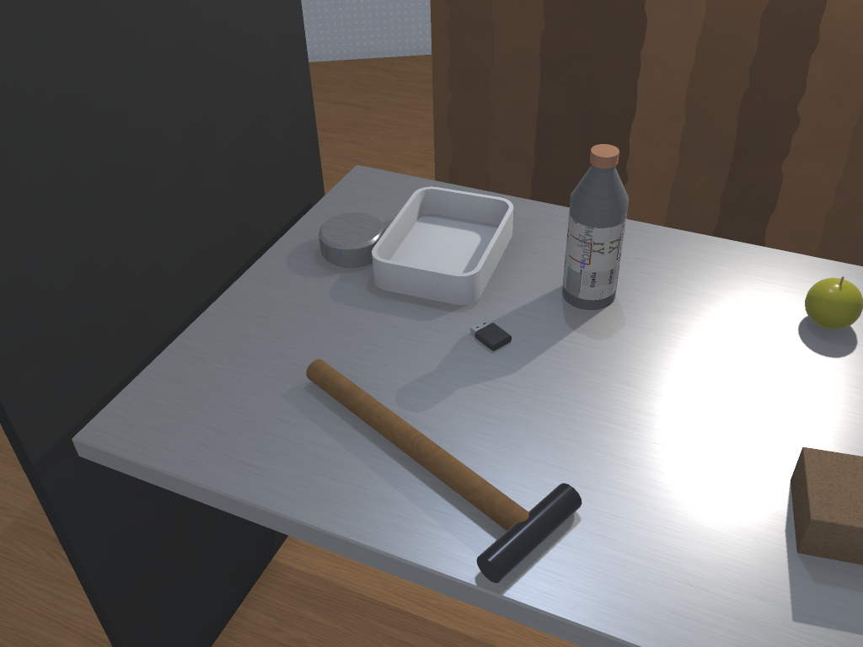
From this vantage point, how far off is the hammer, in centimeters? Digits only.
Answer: 77
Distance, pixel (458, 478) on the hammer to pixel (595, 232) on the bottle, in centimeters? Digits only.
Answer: 32.7
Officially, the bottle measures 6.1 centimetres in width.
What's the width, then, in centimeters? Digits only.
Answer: 6.1
